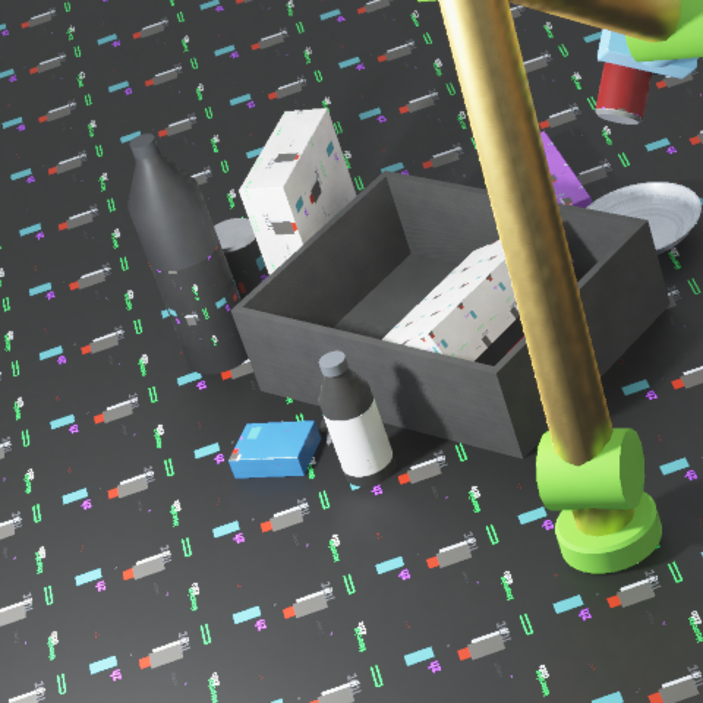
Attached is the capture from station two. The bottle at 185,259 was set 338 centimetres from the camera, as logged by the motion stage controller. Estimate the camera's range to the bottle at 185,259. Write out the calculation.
Depth ~ 338.0 cm (as stated)
There's nothing to calculate: the depth is 338.0 cm.
